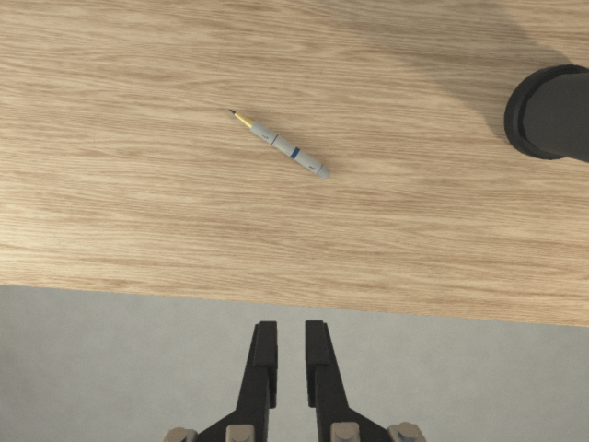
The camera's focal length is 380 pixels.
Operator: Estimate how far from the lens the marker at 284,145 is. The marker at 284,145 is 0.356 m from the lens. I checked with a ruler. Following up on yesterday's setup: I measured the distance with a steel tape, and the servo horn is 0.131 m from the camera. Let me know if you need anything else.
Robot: 0.356 m
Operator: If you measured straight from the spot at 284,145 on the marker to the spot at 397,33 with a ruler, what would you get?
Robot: 0.141 m
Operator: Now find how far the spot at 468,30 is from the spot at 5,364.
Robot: 1.831 m
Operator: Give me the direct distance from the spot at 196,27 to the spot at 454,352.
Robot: 1.455 m
